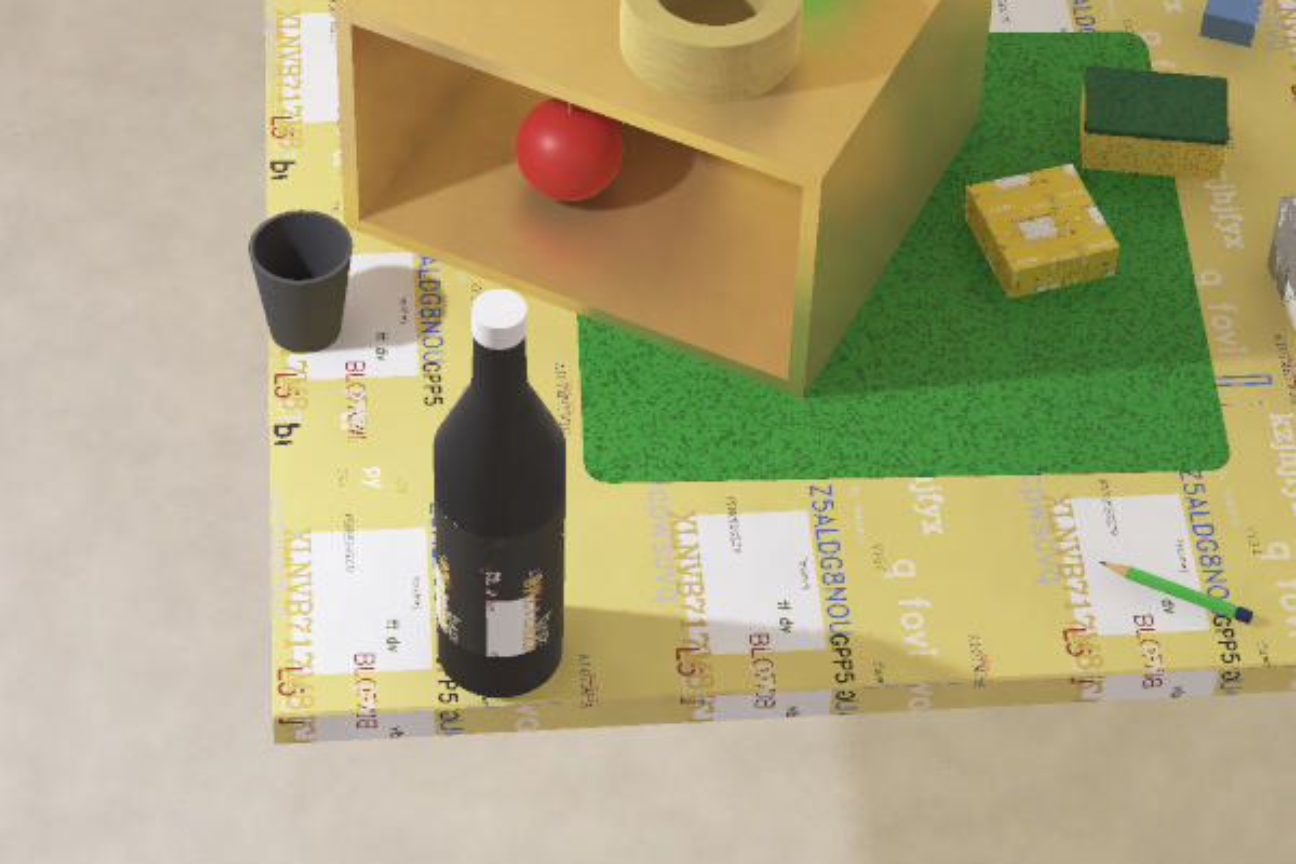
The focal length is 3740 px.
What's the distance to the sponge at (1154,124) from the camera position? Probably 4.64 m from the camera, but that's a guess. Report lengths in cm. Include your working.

True size ≈ 10.3 cm
Endpoints: (1080, 116), (1228, 129)
Size in pixels = √((1228 − 1080)² + (129 − 116)²) = 149 px
Depth = focal length × true size ÷ size in pixels = 3740 × 10.3 ÷ 149 = 258.5 cm
